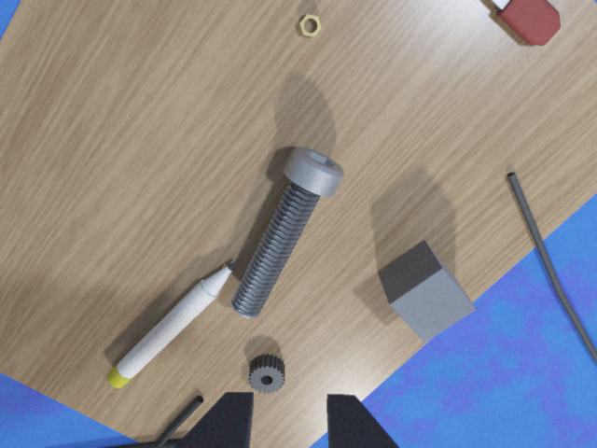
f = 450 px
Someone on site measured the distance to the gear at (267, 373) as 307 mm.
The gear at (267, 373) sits 307 mm from the camera.
